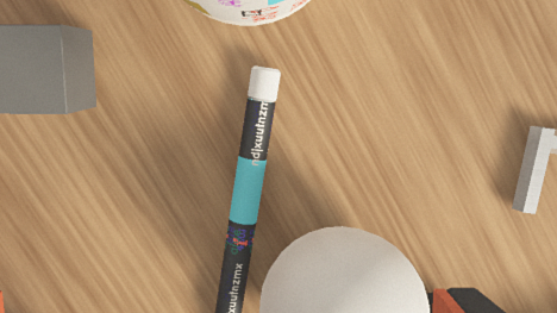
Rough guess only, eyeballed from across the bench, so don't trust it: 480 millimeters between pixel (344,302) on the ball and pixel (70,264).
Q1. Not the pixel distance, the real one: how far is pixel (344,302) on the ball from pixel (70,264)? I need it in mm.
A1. Close to 114 millimeters.

